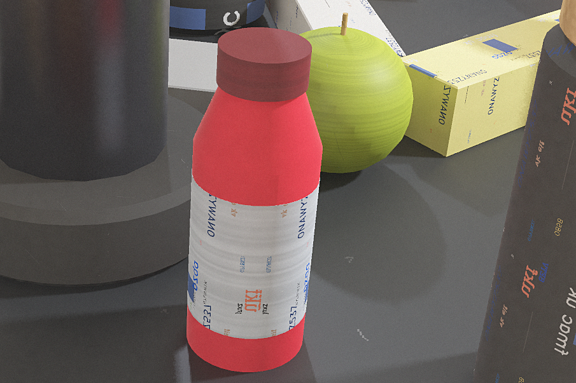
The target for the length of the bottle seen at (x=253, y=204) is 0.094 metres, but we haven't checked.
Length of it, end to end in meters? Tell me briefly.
The true length of the bottle seen at (x=253, y=204), not its pixel size, is 0.121 metres.
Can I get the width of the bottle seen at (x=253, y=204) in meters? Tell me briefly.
Width-wise, the bottle seen at (x=253, y=204) comes in at 0.042 metres.
